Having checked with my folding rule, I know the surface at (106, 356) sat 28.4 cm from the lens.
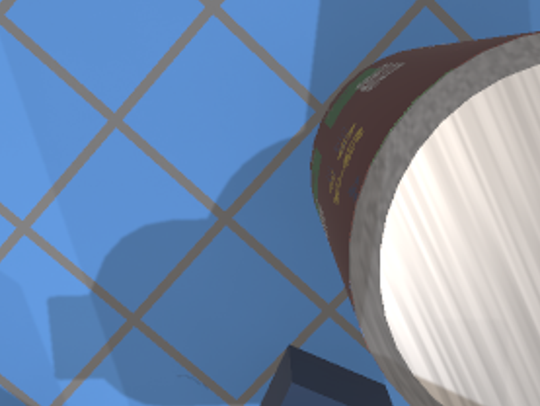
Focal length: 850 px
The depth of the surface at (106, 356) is 28.4 cm.
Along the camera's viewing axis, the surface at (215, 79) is 27.1 cm out.
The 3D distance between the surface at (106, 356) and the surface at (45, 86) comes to 8.9 cm.
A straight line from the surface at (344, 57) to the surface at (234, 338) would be 9.7 cm long.
